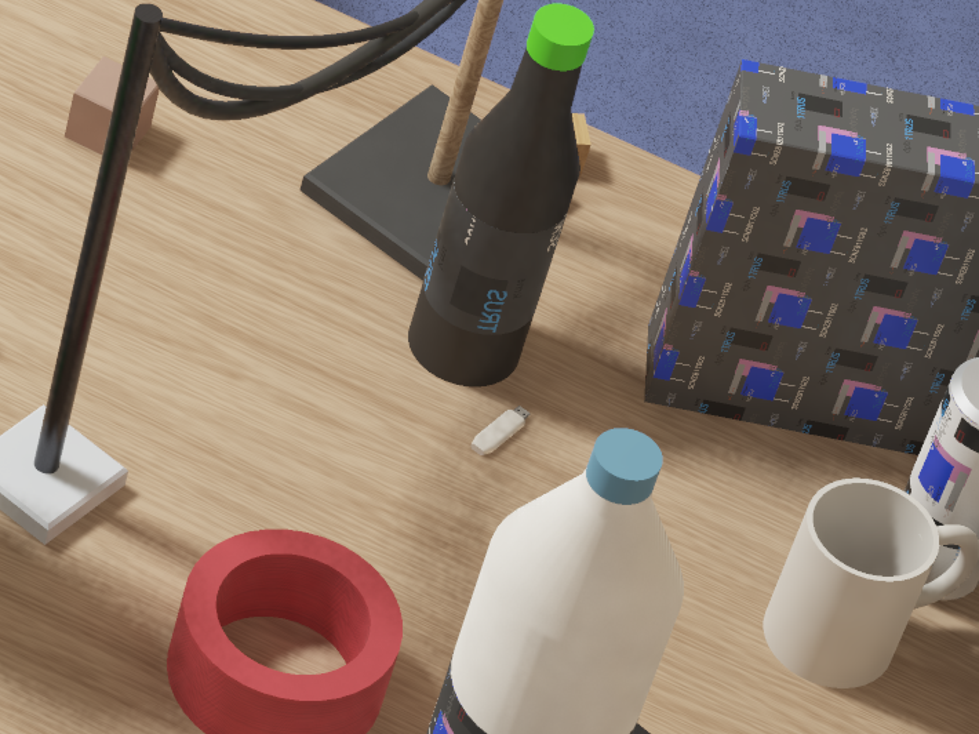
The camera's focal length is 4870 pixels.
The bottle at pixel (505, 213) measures 0.06 m across.
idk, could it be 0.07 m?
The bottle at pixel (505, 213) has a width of 0.06 m.
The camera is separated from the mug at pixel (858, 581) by 2.37 m.
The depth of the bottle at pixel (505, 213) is 2.44 m.
